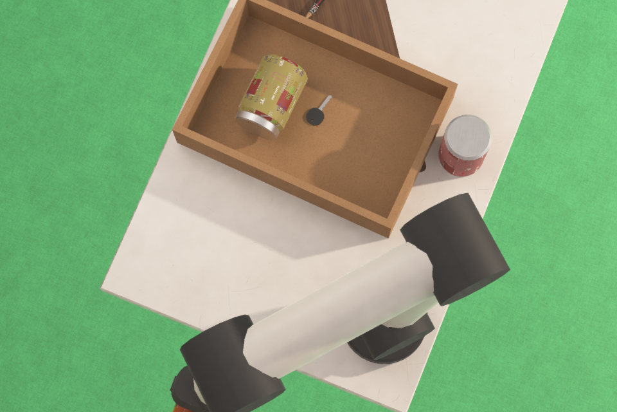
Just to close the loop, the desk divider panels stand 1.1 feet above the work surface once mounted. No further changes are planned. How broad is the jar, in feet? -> 0.3 feet
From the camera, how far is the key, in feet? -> 7.2 feet
